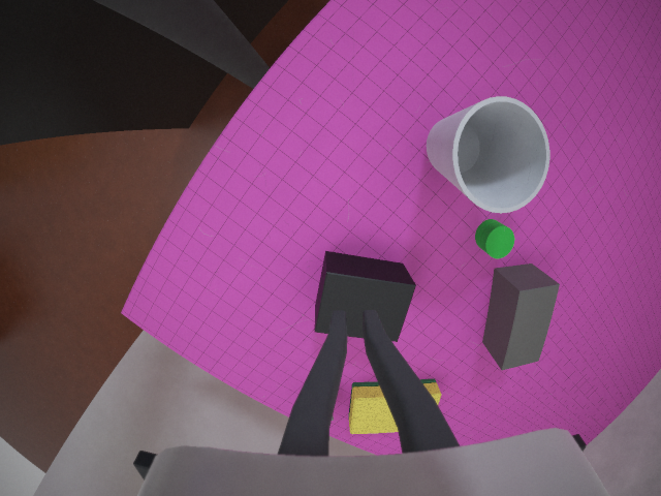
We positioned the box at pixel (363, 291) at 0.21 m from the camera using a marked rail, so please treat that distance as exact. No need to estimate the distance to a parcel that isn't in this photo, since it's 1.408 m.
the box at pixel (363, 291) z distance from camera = 0.21 m
